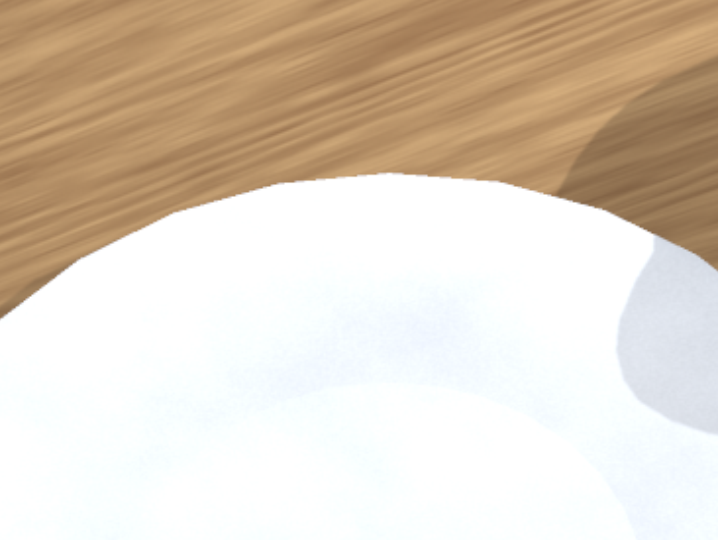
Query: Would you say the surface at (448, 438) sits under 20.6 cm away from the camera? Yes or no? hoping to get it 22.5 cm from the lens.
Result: yes
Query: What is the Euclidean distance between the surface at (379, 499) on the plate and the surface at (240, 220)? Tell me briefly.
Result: Around 7.5 cm, point to point.
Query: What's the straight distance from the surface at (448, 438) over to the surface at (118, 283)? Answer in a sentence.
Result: I get 7.8 cm.
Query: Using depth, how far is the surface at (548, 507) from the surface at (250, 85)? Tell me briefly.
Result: Around 11.3 cm, point to point.
